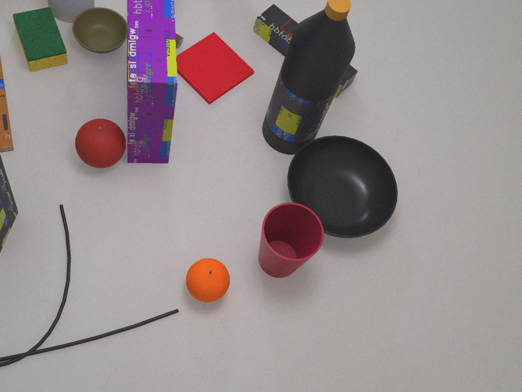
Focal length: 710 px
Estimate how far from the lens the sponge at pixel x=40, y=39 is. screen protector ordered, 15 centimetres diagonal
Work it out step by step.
Actual size ≈ 9.9 cm
Opposite edges: (30, 10), (50, 67)
Size in pixels = sqrt((50 - 30)^2 + (67 - 10)^2) = 60 px
Depth = focal length * actual size / size in pixels = 710 * 9.9 / 60 = 117.2 cm
